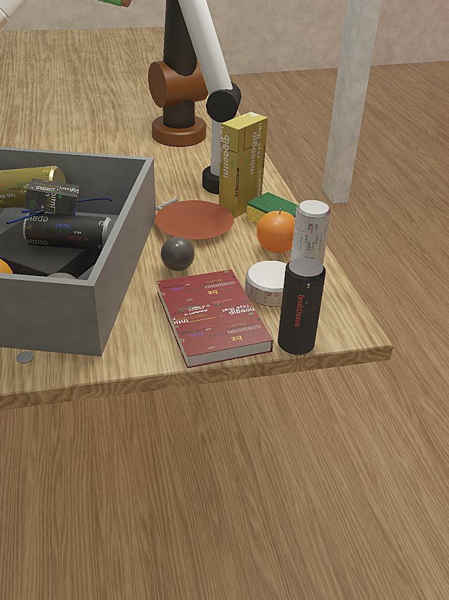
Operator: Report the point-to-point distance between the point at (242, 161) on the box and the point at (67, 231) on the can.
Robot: roughly 35cm
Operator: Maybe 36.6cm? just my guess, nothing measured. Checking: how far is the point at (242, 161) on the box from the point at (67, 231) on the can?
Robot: roughly 35cm
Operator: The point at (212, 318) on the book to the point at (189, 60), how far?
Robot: roughly 71.2cm
